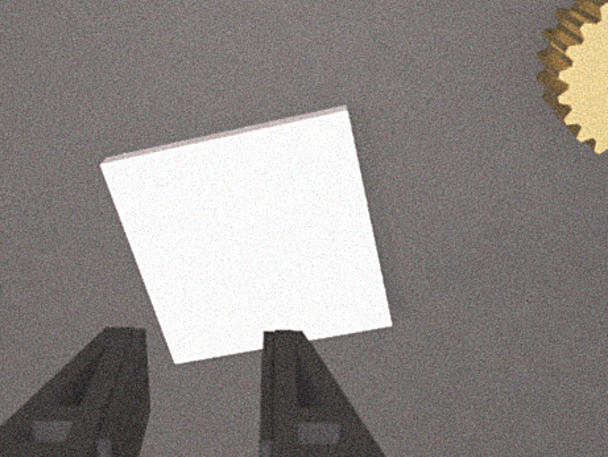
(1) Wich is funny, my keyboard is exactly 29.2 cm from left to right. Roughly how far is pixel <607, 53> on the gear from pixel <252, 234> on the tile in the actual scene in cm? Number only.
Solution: 7.9
